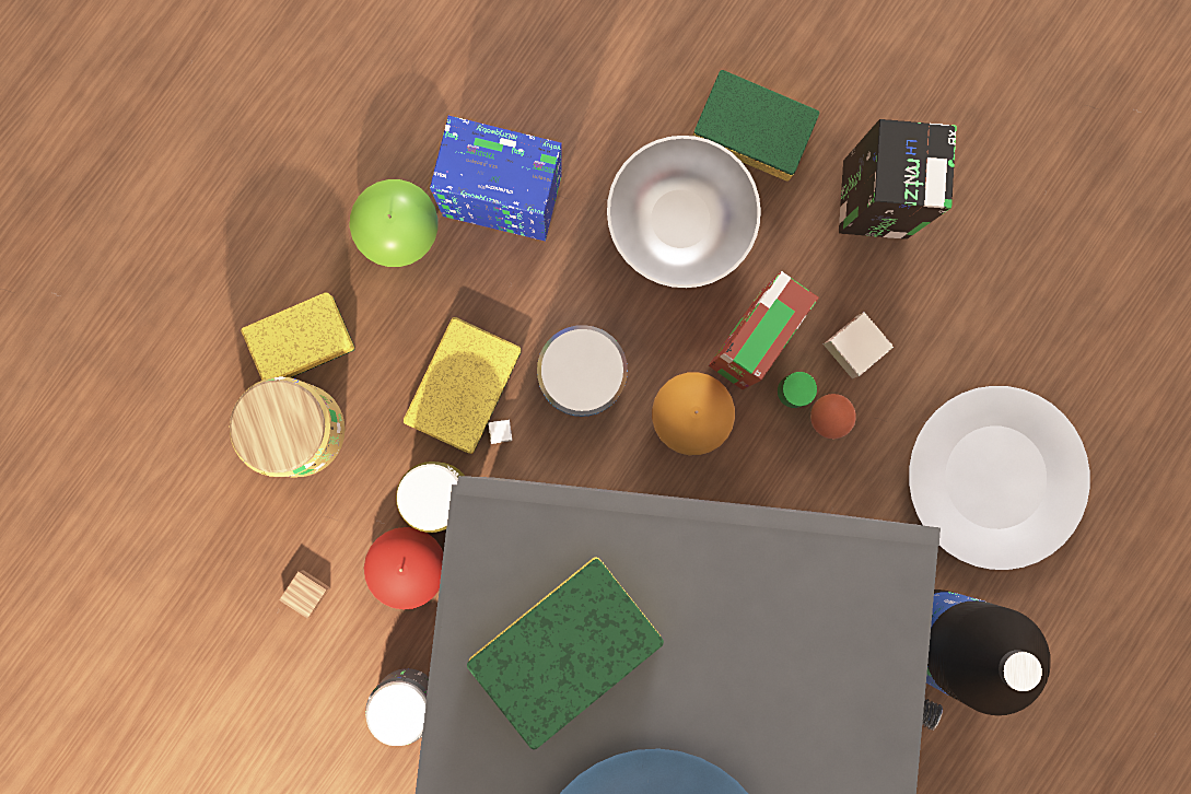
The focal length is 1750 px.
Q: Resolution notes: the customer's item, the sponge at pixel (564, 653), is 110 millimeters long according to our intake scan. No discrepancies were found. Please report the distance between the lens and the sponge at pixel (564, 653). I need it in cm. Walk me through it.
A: Actual size ≈ 11.0 cm (from the question)
Endpoints: (498, 707), (631, 599)
Size in the image = sqrt((631 - 498)^2 + (707 - 599)^2) = 171 px
Depth = focal length * actual size / size in the image = 1750 * 11.0 / 171 = 112.6 cm
